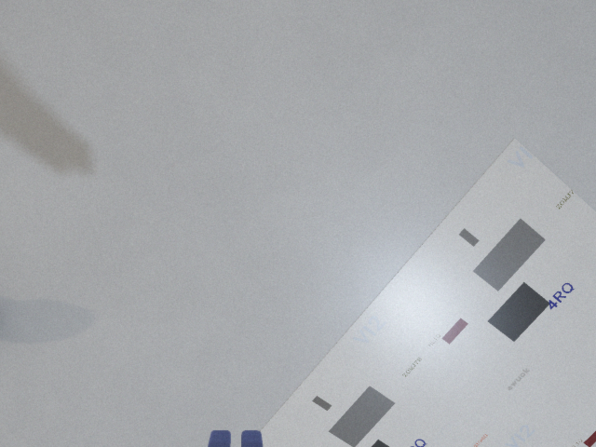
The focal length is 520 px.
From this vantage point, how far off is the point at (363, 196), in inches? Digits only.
8.6
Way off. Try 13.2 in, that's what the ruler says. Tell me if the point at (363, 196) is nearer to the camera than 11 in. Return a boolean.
False
